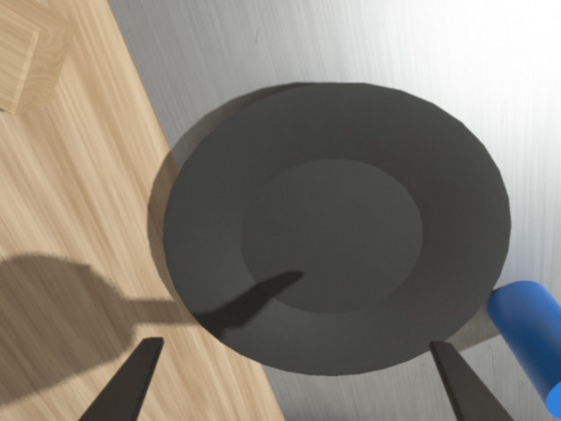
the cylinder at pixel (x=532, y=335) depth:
0.184 m.
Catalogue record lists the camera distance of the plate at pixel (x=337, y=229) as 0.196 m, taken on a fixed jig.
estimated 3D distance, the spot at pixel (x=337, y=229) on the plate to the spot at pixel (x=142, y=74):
0.116 m.
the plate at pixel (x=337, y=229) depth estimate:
0.196 m.
